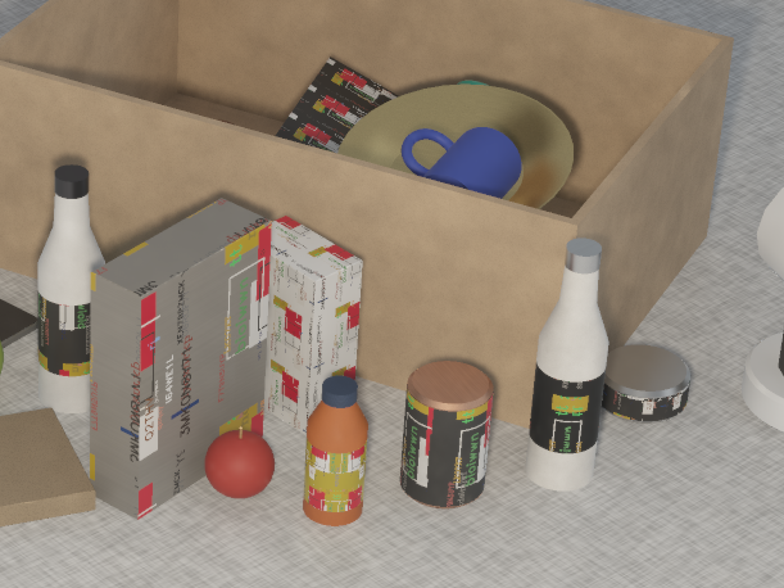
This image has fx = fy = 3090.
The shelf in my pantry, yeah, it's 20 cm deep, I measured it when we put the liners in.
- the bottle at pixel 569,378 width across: 6 cm
